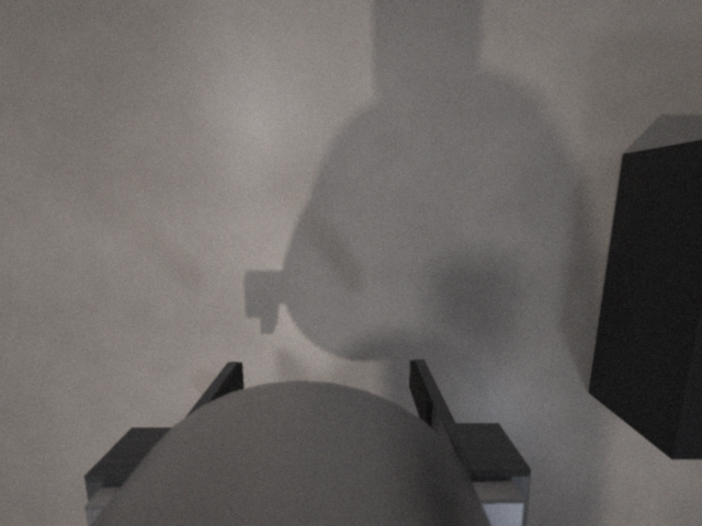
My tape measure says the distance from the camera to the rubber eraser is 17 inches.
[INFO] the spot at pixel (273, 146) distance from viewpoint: 7 inches
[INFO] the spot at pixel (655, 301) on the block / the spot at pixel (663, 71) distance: 4 inches
